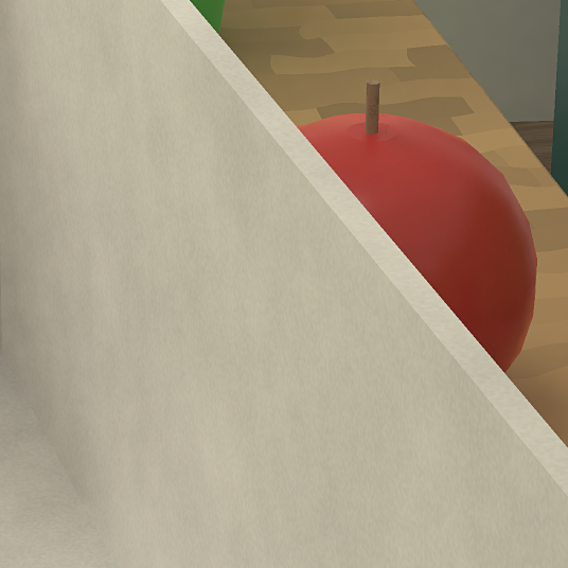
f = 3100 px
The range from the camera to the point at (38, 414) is 60 cm.
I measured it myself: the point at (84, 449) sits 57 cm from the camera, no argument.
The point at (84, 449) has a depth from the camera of 57 cm.
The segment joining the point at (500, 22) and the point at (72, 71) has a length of 238 cm.
